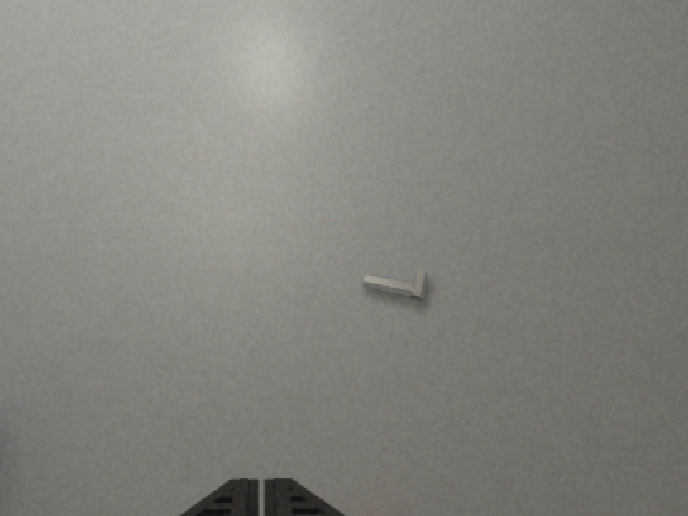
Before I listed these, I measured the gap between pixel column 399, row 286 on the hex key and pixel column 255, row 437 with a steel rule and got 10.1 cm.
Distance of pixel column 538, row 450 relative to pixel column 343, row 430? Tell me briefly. It comes to 8.7 cm.
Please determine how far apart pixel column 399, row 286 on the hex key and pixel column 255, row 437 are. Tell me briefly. It's 10.1 cm, as stated.
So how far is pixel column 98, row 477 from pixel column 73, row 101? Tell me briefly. Straight line: 22.3 cm.
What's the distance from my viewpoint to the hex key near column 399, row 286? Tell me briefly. The camera is 35.8 cm from the hex key near column 399, row 286.
